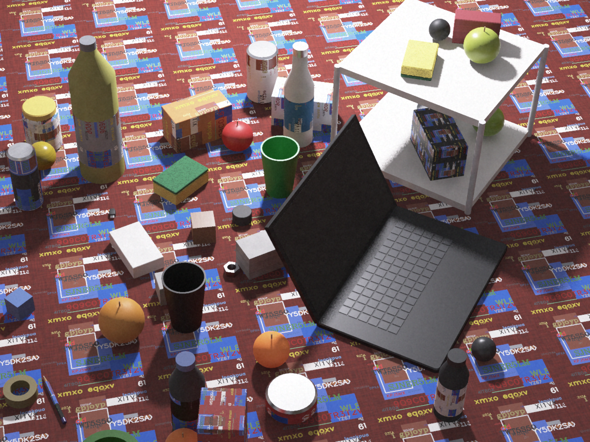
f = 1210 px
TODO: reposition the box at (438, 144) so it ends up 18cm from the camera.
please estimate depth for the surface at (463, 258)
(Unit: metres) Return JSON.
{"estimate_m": 2.24}
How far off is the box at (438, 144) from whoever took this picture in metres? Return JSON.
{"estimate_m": 2.35}
